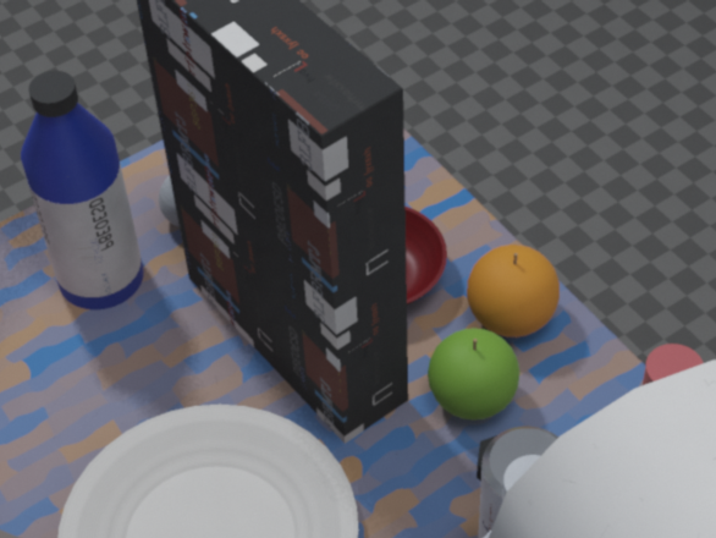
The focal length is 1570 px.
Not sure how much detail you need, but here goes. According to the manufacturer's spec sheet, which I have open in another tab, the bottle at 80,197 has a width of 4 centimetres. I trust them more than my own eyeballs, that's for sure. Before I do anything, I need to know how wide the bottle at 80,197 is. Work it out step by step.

Actual span = 4.0 cm, as given
There's nothing to calculate: the width is 4.0 cm.
